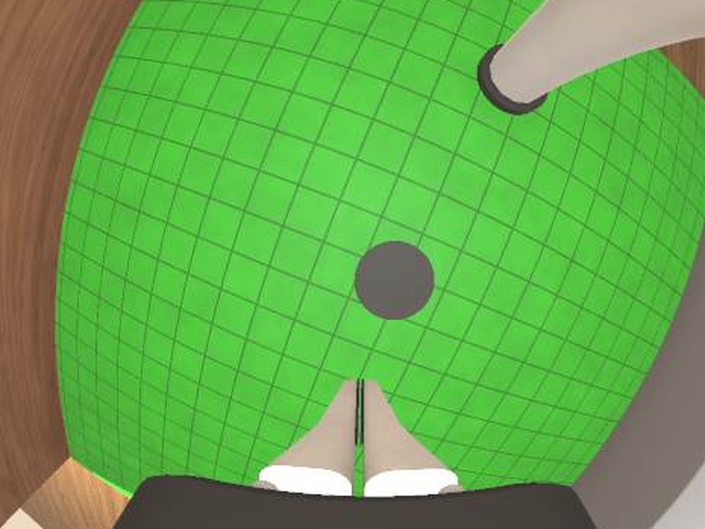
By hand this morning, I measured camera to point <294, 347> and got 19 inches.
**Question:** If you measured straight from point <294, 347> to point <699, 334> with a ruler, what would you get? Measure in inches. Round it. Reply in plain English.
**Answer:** A straight line from point <294, 347> to point <699, 334> would be 31 inches long.

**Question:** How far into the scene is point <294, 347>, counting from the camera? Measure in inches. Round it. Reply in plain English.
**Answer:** Seen from the camera, point <294, 347> lies at a depth of 19 inches.

